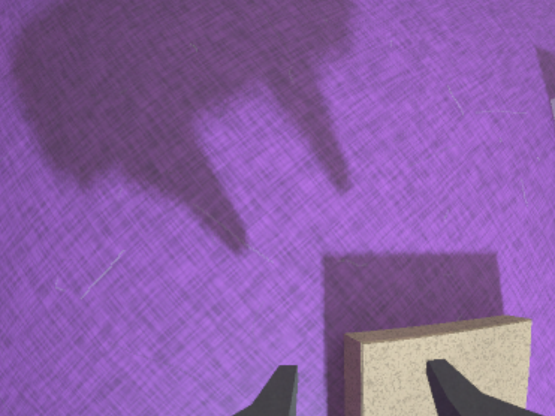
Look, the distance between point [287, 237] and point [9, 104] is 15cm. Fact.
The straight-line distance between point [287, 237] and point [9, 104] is 15cm.
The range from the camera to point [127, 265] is 14.3cm.
